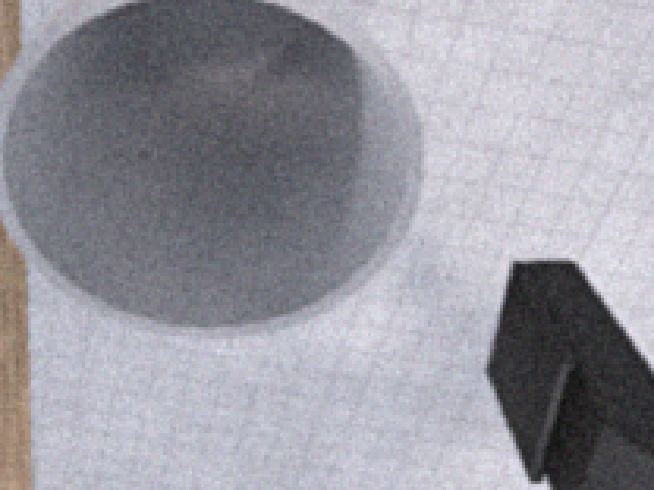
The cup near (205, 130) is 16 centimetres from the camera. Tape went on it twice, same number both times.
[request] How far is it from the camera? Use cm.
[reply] 16 centimetres
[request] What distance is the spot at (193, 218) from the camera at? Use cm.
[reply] 14.4 centimetres
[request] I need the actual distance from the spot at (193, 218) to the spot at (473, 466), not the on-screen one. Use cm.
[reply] 13.9 centimetres
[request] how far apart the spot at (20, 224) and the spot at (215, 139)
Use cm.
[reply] 5.1 centimetres
